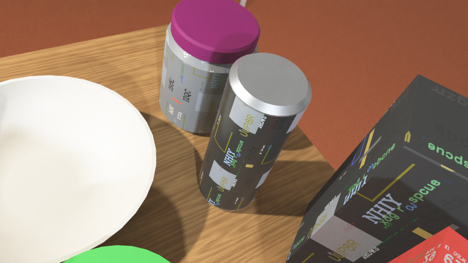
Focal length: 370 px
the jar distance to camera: 28 centimetres
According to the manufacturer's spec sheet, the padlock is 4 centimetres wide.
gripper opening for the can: 5 centimetres
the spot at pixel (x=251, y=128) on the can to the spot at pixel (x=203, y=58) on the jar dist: 9 centimetres
